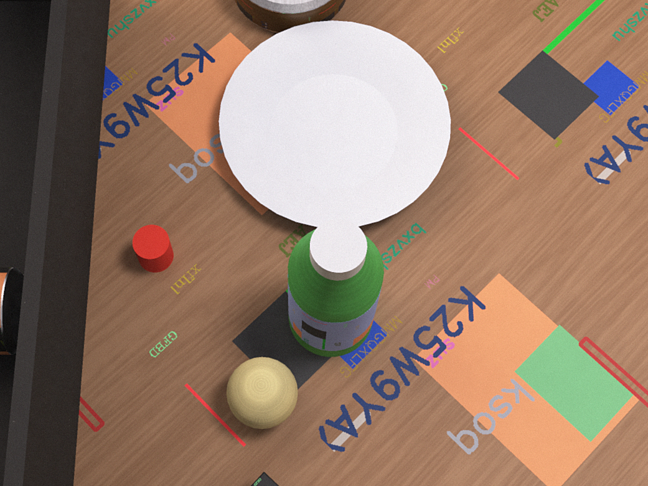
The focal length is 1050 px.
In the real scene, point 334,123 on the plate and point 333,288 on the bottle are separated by 0.184 m, point to point.
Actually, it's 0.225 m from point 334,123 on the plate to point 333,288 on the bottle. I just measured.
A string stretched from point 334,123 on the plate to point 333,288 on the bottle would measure 0.225 m.
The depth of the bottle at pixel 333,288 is 0.692 m.
